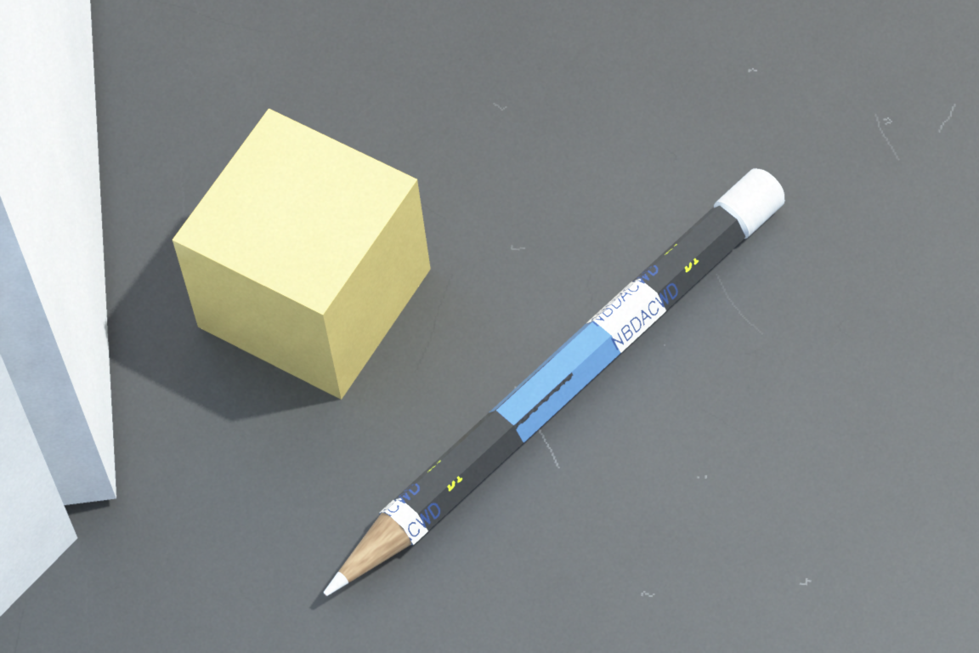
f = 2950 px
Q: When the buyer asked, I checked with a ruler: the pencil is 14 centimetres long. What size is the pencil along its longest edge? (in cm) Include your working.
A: Real size = 14.0 cm (as stated)
Answer: 14.0 cm
